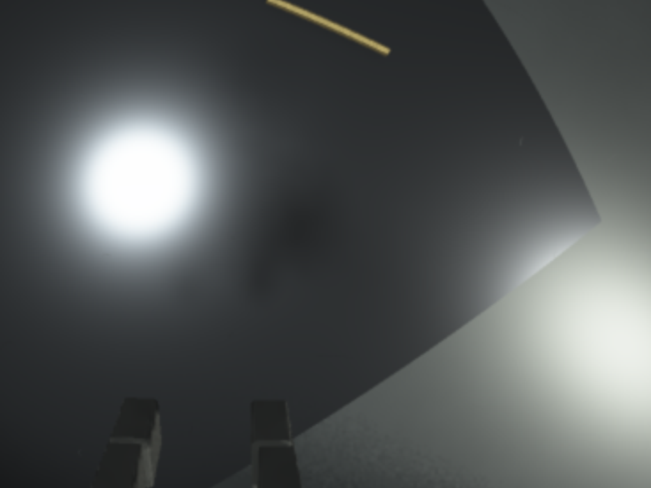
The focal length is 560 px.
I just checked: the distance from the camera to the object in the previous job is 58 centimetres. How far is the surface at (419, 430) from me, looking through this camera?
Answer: 22.9 centimetres
